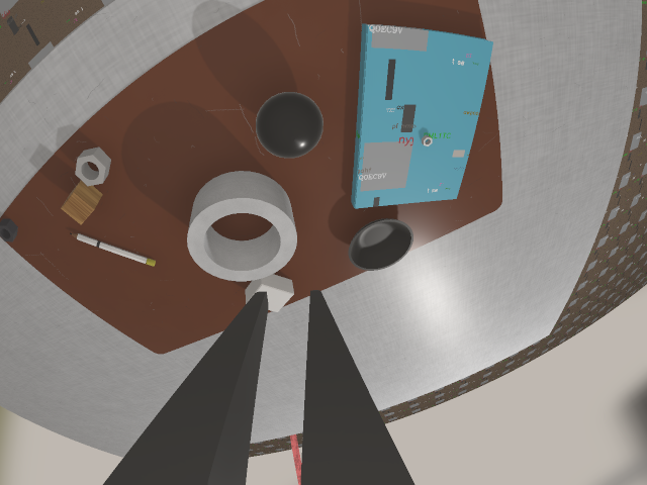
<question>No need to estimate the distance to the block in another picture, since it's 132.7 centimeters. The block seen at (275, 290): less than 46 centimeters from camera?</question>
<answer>yes</answer>
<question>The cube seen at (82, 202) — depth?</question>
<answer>25.7 centimeters</answer>
